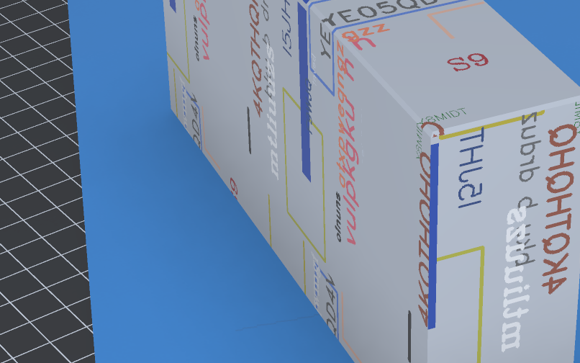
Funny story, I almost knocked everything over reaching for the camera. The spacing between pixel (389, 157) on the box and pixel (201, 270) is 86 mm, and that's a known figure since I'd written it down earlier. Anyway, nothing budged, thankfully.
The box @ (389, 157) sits 333 mm from the camera.
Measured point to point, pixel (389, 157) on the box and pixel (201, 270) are 86 mm apart.
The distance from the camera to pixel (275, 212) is 404 mm.
